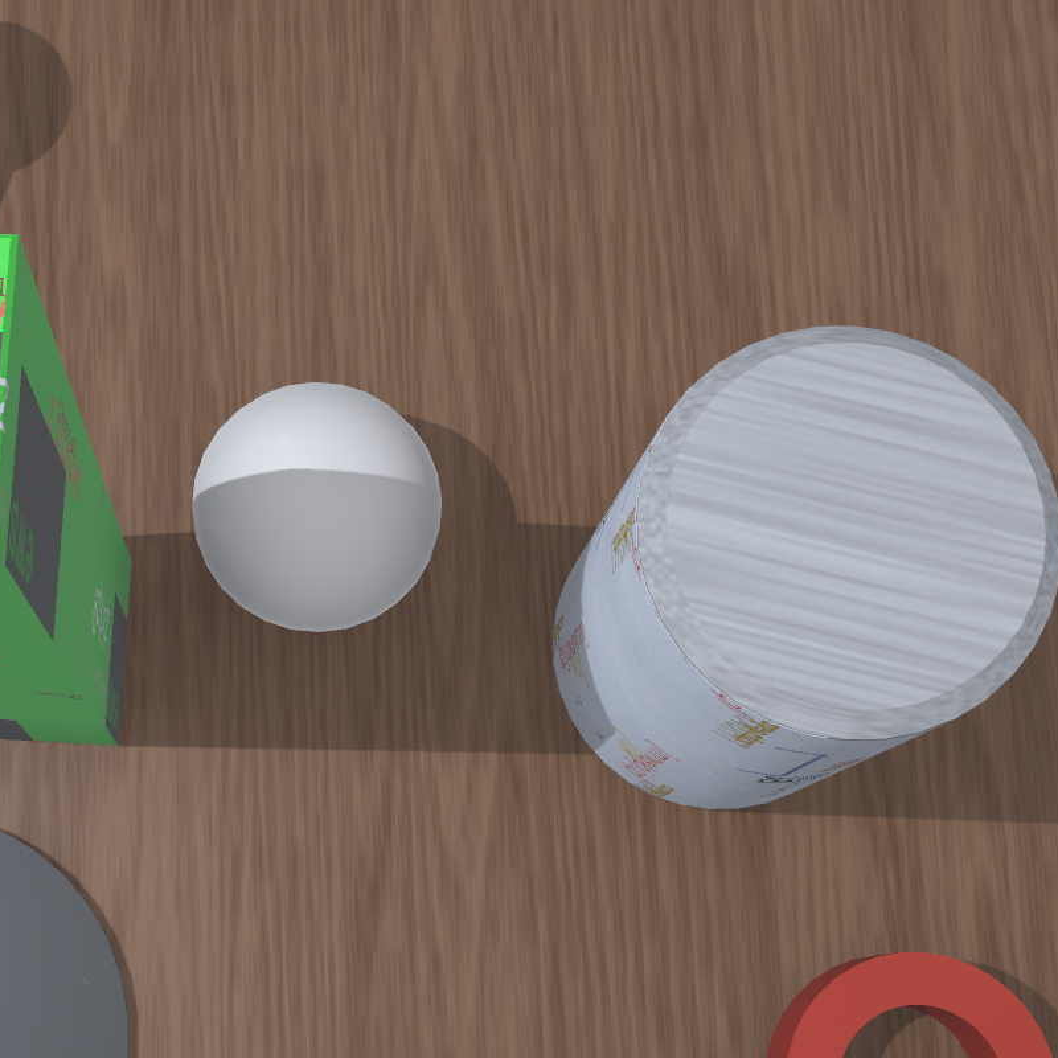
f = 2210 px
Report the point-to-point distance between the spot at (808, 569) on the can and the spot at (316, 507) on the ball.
~10.8 cm
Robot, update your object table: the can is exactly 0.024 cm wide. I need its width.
About 6.4 cm, going by the photo. Is 0.024 cm a typo?
